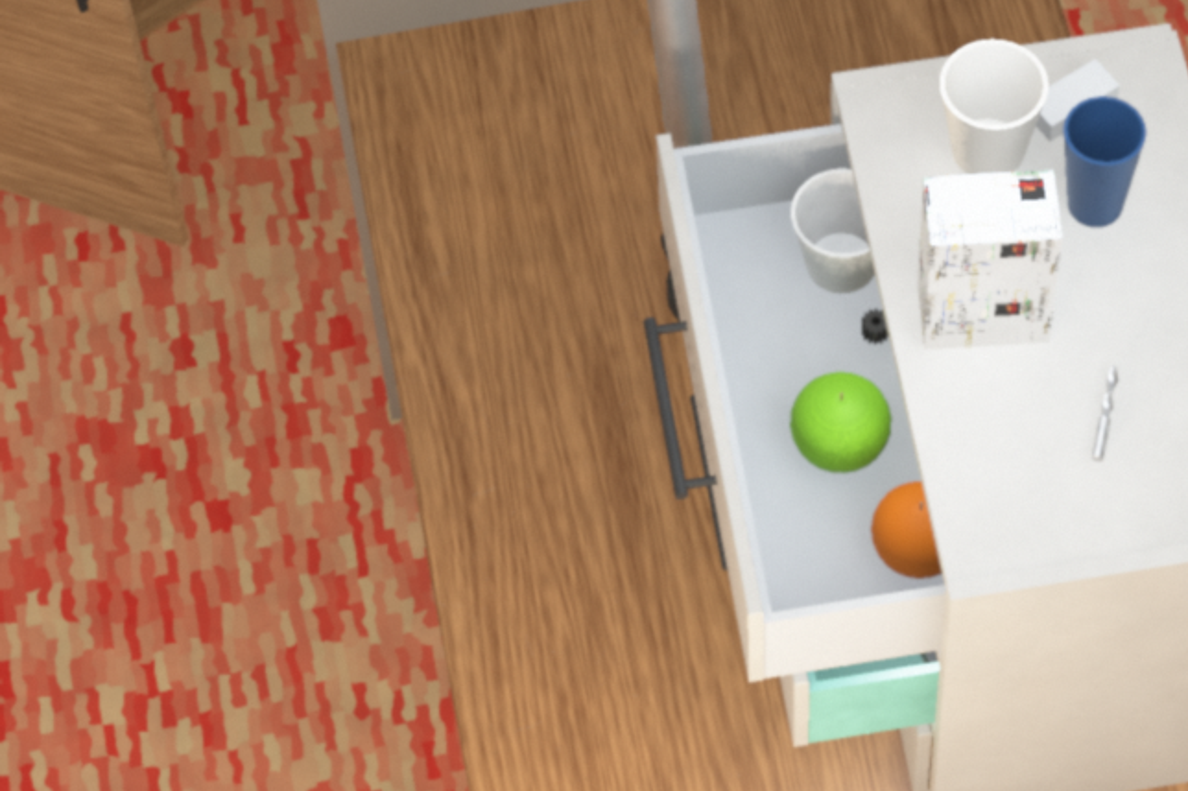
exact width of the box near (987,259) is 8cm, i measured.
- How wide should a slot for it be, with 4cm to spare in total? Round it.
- 12cm
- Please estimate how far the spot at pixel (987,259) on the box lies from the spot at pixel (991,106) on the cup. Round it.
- ~18cm
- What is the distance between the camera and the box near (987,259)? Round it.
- ~214cm
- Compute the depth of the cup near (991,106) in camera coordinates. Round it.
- ~230cm
